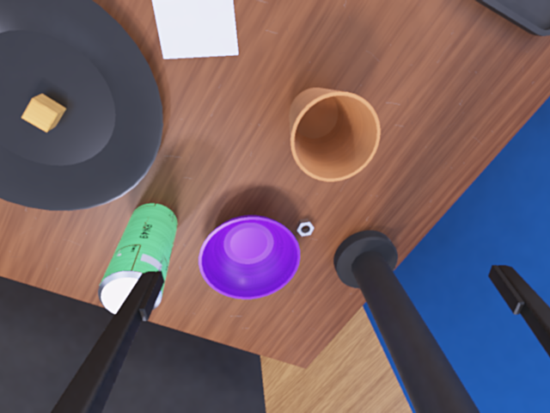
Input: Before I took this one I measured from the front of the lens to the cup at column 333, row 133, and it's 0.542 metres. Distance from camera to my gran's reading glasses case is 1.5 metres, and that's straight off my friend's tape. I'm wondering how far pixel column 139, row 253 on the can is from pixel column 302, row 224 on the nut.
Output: 0.271 metres
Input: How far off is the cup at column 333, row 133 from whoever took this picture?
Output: 0.542 metres
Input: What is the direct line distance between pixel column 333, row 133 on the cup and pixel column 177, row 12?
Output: 0.265 metres
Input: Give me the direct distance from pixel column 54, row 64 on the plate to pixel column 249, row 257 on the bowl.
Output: 0.401 metres
